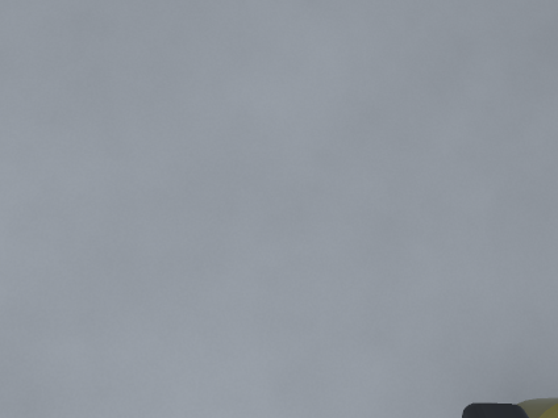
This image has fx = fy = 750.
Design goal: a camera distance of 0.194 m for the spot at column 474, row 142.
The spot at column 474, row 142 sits 0.262 m from the camera.
